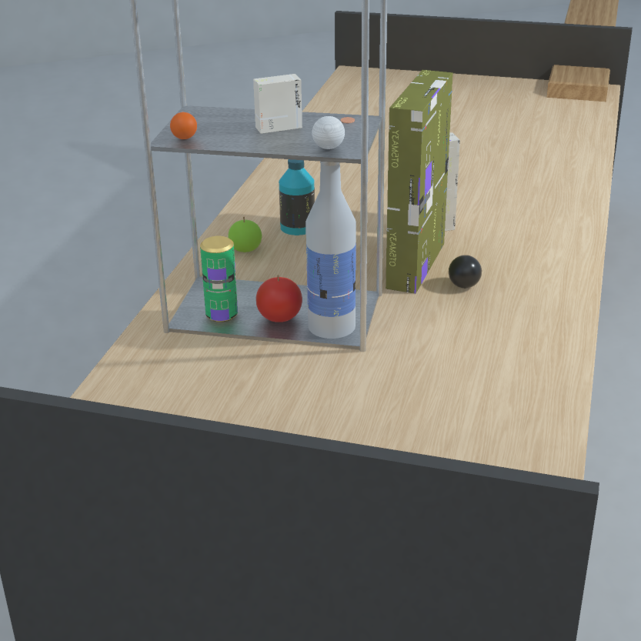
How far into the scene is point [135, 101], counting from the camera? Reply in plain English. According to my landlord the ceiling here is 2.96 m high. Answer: Somewhere near 4.45 m.
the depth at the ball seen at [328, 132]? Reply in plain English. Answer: It's 1.49 m away.
